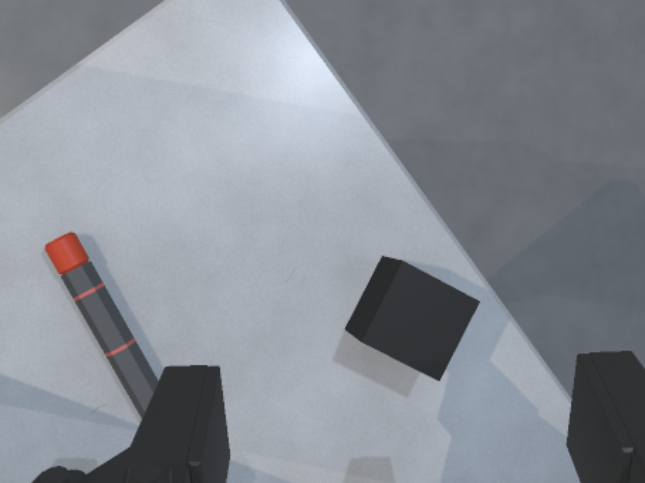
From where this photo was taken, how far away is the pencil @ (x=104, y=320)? approximately 27.2 cm
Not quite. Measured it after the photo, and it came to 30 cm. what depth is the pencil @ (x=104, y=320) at 30 cm
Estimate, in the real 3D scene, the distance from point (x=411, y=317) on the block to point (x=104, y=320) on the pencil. approximately 11 cm
